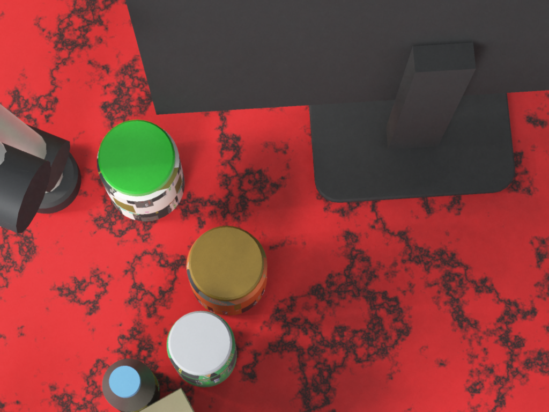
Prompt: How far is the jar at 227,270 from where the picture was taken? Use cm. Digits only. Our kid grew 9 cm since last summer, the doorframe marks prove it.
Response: 136

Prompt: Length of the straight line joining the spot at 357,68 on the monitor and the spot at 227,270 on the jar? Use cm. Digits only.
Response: 25

